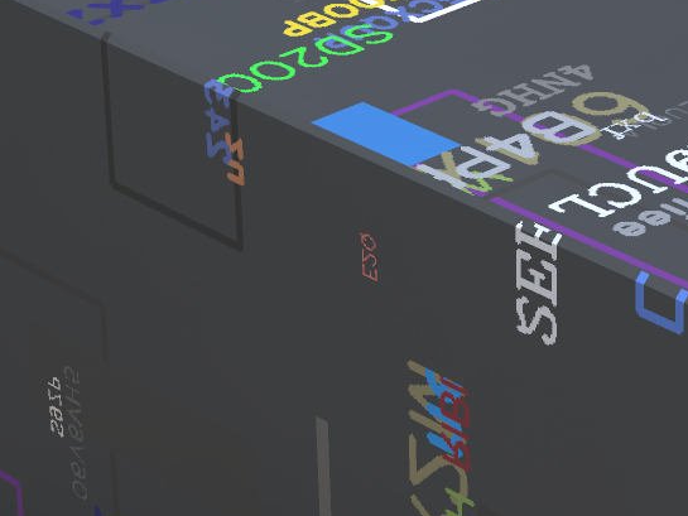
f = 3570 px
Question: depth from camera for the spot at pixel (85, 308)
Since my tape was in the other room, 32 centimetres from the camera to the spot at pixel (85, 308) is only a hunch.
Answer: 41.6 centimetres

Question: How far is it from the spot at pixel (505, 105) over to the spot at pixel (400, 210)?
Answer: 1.9 centimetres

